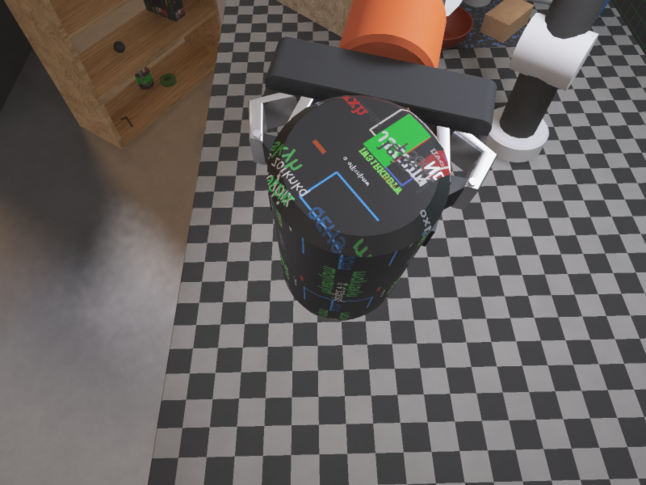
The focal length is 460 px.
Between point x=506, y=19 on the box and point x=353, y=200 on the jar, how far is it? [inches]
around 33.7 inches
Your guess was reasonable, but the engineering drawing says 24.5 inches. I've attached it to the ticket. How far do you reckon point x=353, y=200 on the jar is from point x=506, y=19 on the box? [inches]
24.5 inches
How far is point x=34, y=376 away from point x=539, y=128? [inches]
around 42.7 inches
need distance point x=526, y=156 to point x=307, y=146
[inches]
around 17.7 inches
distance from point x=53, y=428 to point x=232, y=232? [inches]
around 30.3 inches
